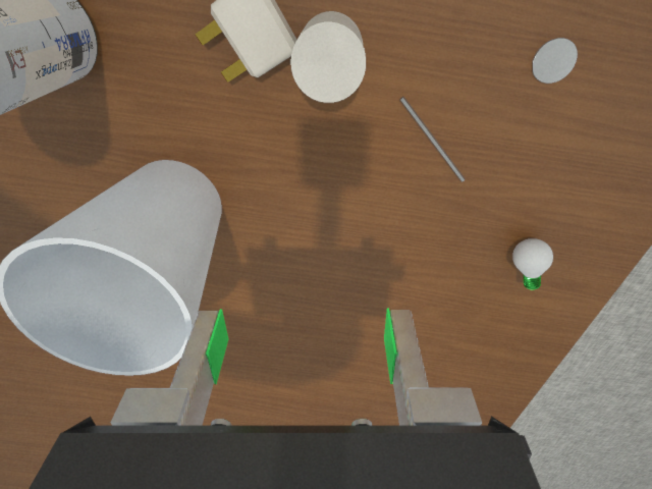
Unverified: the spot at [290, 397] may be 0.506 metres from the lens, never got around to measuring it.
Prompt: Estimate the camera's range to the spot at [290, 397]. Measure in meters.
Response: 0.419 metres

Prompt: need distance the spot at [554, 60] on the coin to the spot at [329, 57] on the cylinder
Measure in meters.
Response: 0.131 metres

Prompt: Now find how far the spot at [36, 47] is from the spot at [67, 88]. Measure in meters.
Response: 0.071 metres

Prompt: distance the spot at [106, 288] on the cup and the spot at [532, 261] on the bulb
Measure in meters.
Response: 0.279 metres

